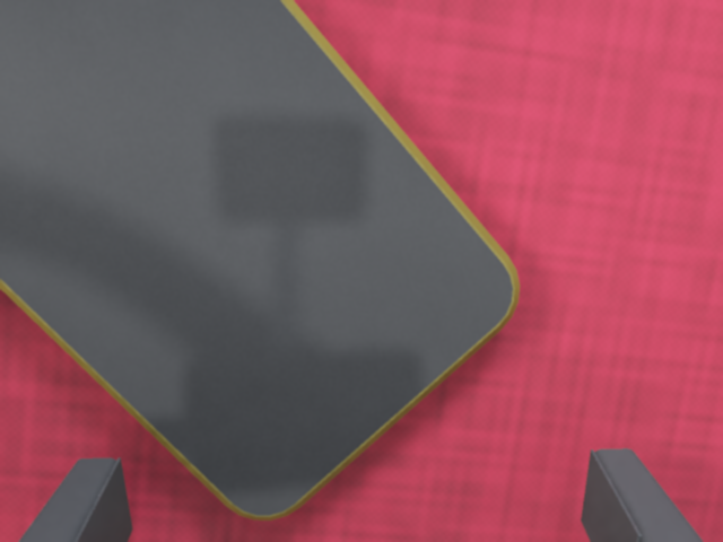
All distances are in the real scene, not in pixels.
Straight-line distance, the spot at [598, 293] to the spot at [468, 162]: 3.9 cm.
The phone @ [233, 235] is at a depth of 12 cm.
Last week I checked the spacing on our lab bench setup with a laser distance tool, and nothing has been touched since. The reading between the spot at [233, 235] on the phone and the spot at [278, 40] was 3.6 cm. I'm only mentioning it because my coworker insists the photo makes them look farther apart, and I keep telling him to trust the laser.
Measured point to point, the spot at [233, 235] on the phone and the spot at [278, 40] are 3.6 cm apart.
